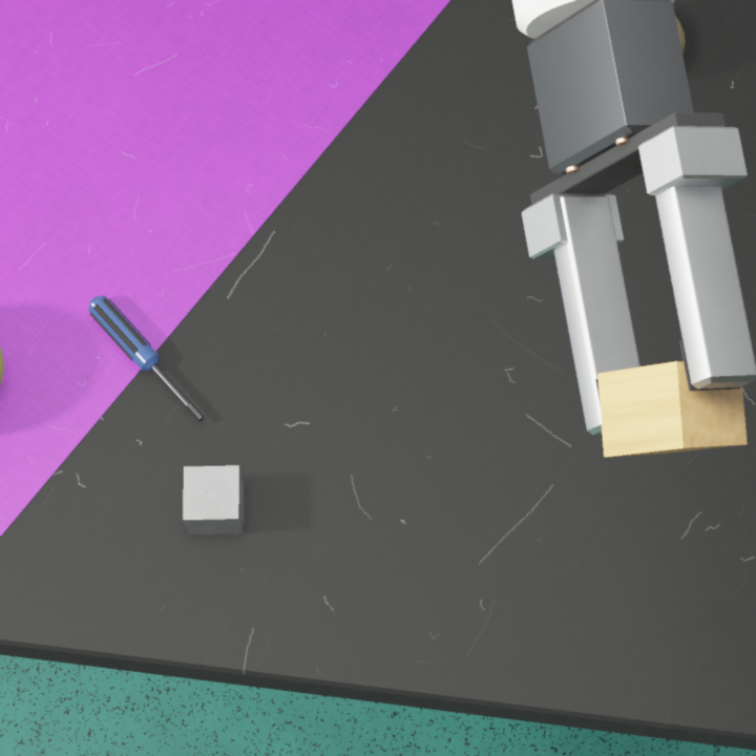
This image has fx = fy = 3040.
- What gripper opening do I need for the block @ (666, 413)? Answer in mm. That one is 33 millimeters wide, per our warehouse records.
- 33 millimeters
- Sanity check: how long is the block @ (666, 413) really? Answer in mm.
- 57 millimeters
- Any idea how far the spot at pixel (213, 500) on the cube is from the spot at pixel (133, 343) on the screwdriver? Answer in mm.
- 98 millimeters
